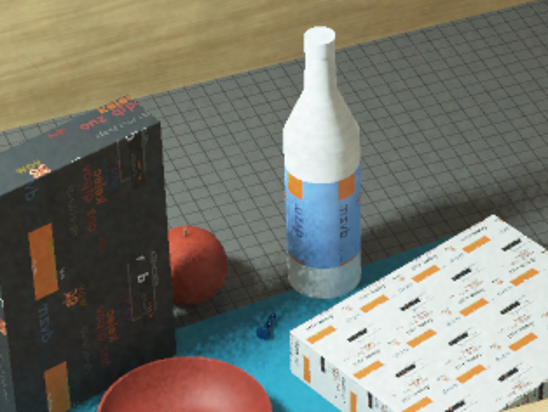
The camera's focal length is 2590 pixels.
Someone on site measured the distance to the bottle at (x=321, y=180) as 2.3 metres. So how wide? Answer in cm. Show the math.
Depth = 230.0 cm, as given
Opposite edges: (285, 163), (359, 161)
Size in the image = √((359 − 285)² + (163 − 161)²) = 74 px
Actual size = depth × size in the image / focal length = 230.0 × 74 / 2590 = 6.6 cm
